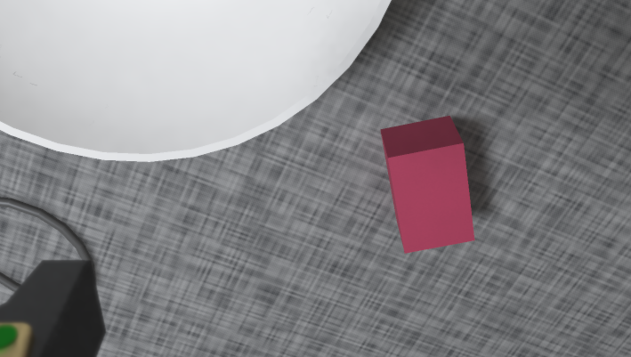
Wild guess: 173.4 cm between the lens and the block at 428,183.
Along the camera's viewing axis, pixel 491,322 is 34 cm out.
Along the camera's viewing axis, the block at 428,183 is 27 cm out.
